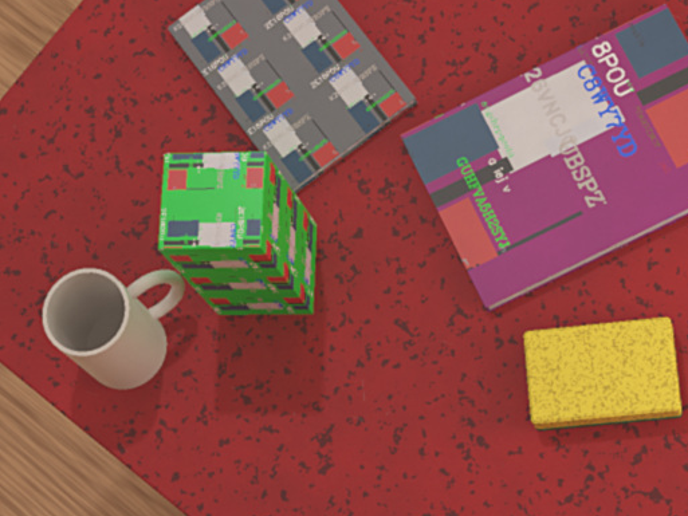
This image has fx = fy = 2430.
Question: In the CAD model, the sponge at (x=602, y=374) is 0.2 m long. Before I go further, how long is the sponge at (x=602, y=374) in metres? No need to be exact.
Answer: 0.2 m

